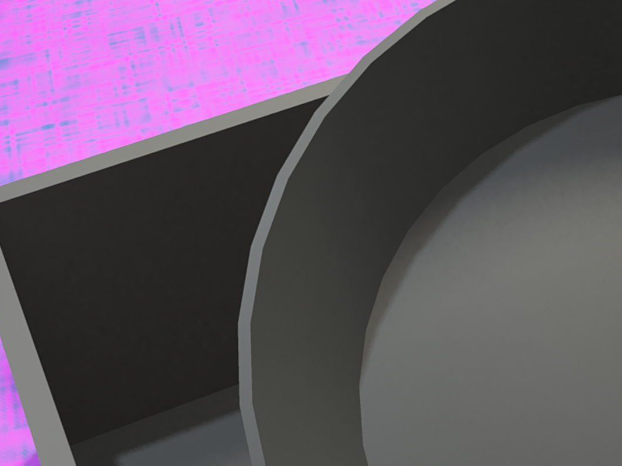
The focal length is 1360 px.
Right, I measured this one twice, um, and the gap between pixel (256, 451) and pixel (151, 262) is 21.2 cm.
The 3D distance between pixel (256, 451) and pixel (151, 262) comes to 21.2 cm.
